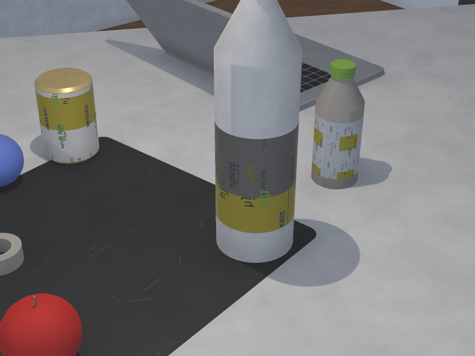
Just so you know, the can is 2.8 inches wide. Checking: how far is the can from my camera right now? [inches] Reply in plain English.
In camera coordinates, the can has a depth of 38.7 inches.
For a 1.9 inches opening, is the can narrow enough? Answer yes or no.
No
